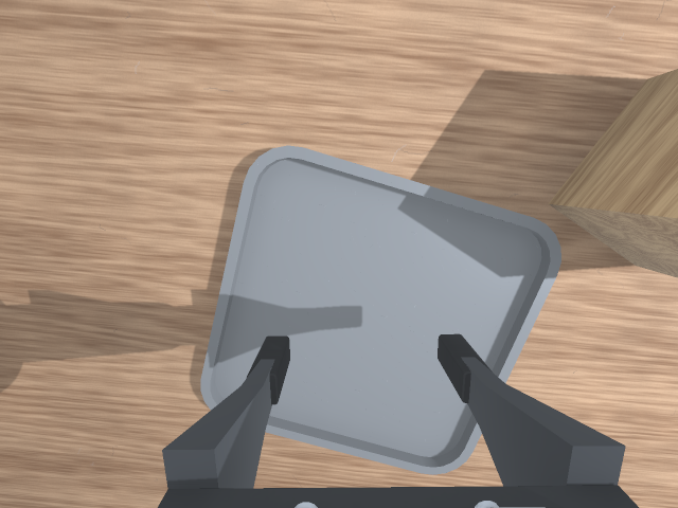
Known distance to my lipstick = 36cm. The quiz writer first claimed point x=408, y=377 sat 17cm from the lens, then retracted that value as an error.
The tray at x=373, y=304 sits 18cm from the camera.
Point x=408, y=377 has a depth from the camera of 19cm.
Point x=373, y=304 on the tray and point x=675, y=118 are 15cm apart.
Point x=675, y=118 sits 13cm from the camera.
